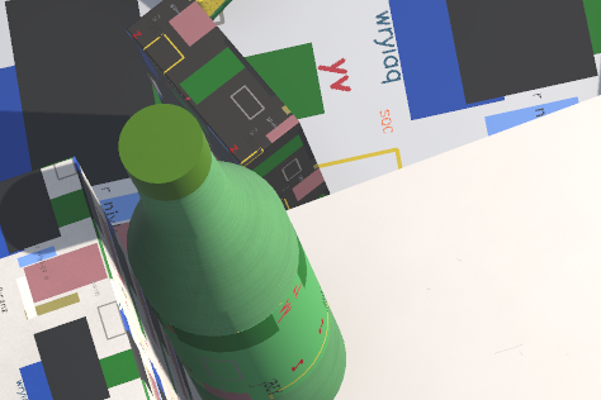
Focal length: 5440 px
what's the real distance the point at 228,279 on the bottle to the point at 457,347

~17 cm

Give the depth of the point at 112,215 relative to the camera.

~284 cm

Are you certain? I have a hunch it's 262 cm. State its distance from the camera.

~284 cm

